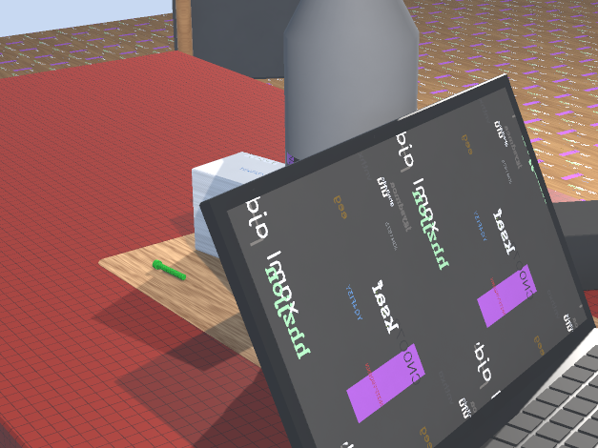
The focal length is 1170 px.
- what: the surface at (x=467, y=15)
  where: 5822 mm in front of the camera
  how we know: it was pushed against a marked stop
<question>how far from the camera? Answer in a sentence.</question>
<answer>The surface at (x=467, y=15) has a depth from the camera of 5822 mm.</answer>
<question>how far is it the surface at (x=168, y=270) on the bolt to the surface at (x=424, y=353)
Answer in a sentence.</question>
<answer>The segment joining the surface at (x=168, y=270) on the bolt and the surface at (x=424, y=353) has a length of 338 mm.</answer>
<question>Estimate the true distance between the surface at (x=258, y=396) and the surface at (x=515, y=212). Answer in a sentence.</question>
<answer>The distance from the surface at (x=258, y=396) to the surface at (x=515, y=212) is 221 mm.</answer>
